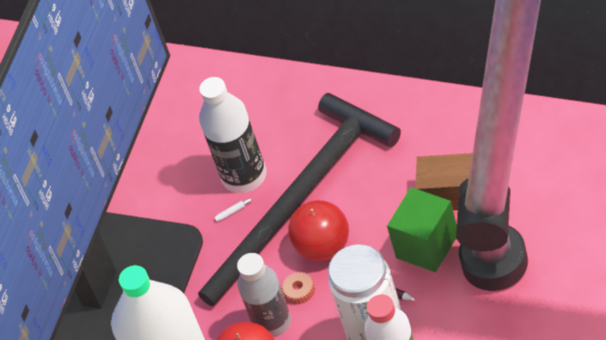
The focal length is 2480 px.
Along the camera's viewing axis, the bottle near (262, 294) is 9.4 feet out.
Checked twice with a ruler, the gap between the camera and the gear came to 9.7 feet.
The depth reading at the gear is 9.7 feet.
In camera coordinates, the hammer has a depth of 9.9 feet.
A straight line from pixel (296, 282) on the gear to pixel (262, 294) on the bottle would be 0.3 feet long.
